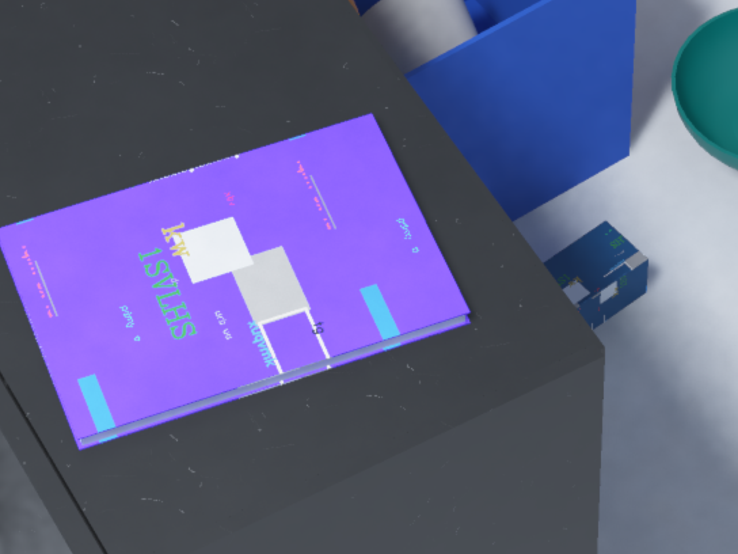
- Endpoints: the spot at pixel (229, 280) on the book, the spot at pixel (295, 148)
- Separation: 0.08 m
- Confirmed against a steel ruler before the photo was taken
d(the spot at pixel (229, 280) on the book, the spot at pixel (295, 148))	0.08 m
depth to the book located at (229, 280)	1.42 m
